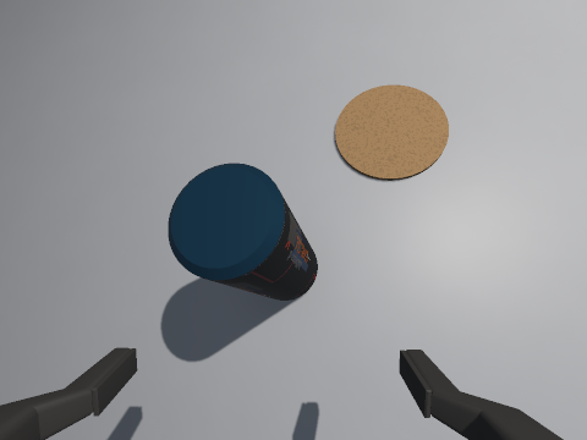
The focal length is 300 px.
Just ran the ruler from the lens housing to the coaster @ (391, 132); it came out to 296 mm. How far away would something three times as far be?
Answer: 888 mm
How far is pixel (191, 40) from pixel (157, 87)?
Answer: roughly 79 mm
